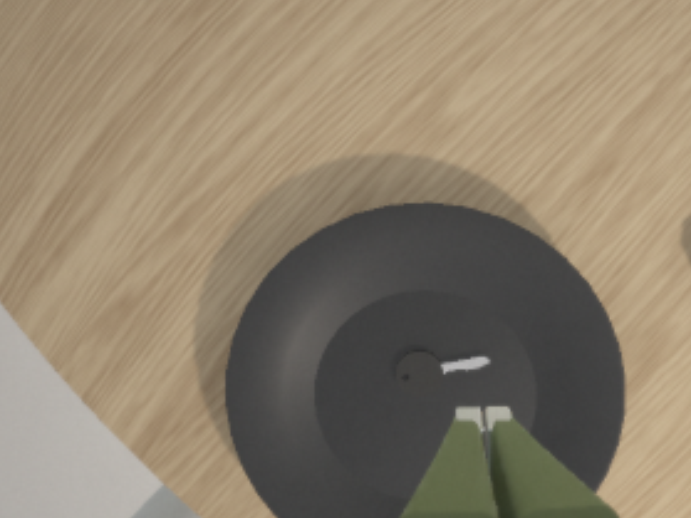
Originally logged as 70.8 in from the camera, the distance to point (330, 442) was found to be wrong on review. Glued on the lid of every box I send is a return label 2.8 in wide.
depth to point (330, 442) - 13.6 in
